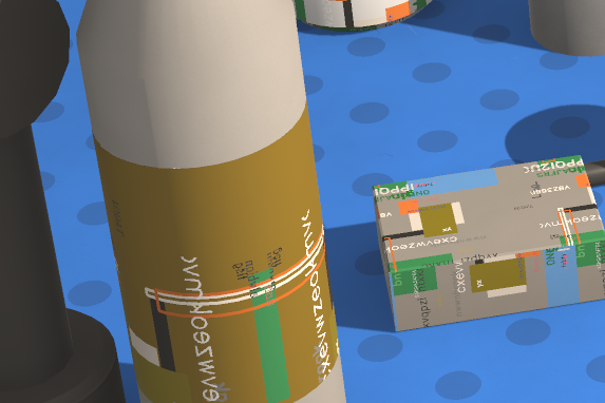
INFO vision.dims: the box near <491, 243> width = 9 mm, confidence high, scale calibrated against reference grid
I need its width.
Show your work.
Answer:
9 mm can't be right, so I'll go by the picture.
Distance ≈ 112.2 cm
Edges: (381, 259), (602, 224)
Size in the image = √((602 − 381)² + (259 − 224)²) = 224 px
Focal length ≈ 2790 px
Actual size = distance × size in the image / focal length = 112.2 × 224 / 2790 = 9.0 cm
